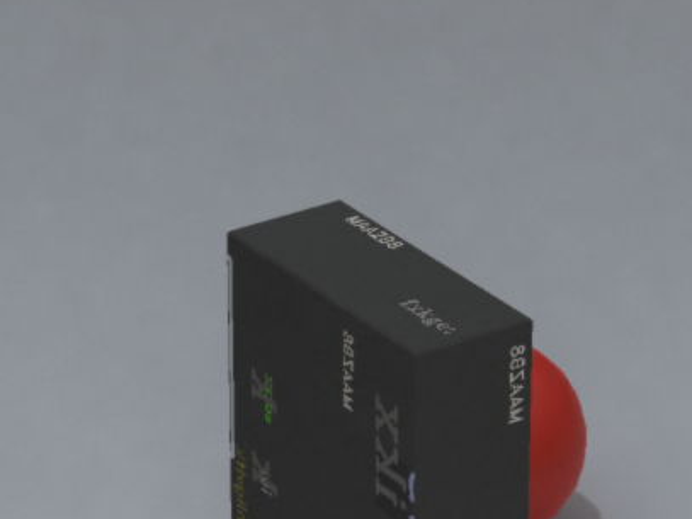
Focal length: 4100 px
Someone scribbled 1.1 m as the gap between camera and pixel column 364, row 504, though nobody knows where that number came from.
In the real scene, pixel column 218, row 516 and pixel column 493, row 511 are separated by 0.249 m, point to point.
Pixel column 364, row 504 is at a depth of 1.092 m.
